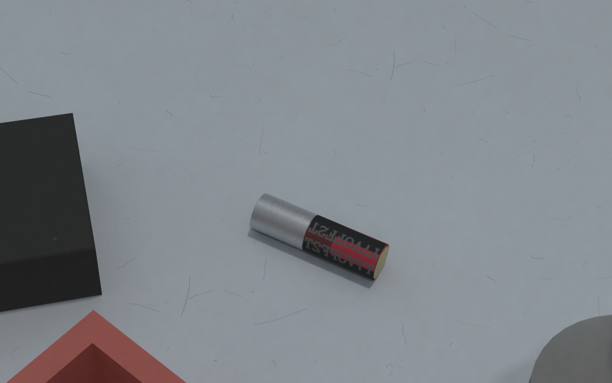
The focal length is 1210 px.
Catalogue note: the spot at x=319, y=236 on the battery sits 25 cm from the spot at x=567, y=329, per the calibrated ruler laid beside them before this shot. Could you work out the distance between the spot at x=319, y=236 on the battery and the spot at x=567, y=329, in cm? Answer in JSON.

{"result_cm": 25}

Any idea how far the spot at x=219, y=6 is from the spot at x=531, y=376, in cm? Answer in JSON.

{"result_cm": 50.3}

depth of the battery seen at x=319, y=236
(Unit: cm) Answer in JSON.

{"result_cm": 78.6}

